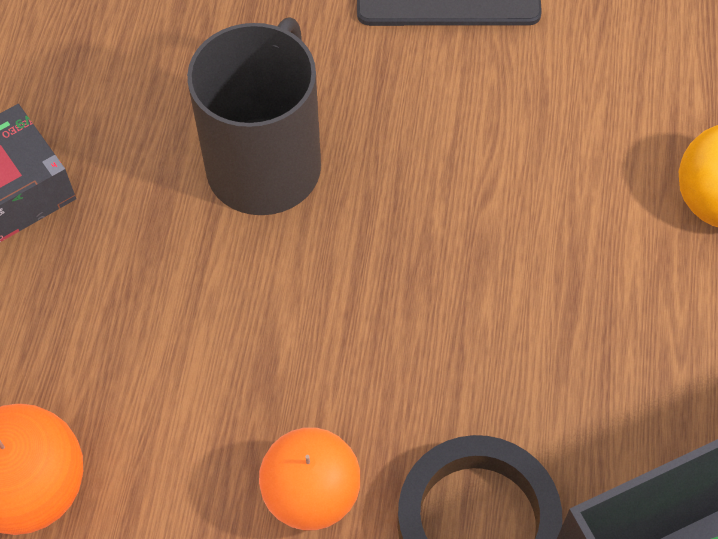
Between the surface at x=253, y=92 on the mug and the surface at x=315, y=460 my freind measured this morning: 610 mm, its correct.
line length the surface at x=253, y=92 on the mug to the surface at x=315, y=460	610 mm.
